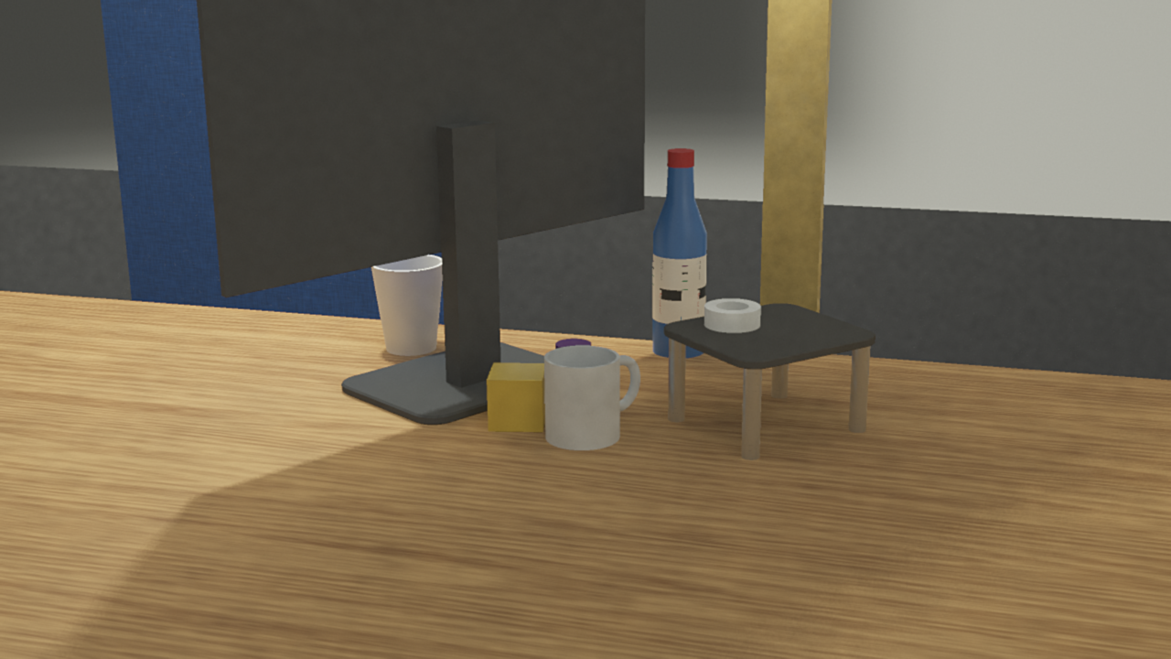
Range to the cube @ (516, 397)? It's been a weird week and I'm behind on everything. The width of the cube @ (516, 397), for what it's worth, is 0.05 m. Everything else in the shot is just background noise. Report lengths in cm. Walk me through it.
True span = 5.0 cm (from the question)
Opposite edges: (488, 397), (544, 397)
Apparent span = 544 - 488 = 56 px
Focal length ~ 1410 px
Depth = focal length * true span / apparent span = 1410 * 5.0 / 56 = 125.9 cm
